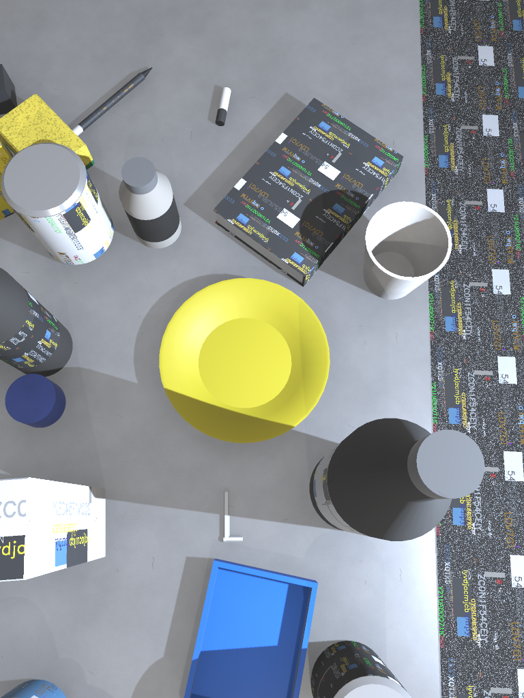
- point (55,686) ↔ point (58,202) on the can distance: 411 millimetres
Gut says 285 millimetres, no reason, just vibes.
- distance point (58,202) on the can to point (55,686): 411 millimetres
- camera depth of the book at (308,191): 601 millimetres
